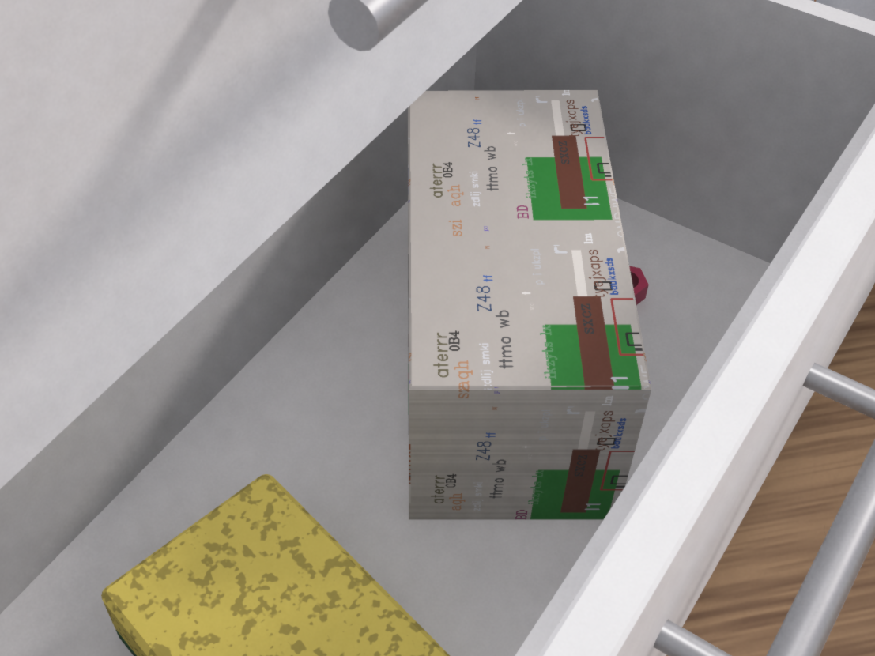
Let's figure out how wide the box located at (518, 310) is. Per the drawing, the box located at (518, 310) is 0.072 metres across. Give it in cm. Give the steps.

True size: about 7.2 cm, as given
There's nothing to calculate: the width is 7.2 cm.
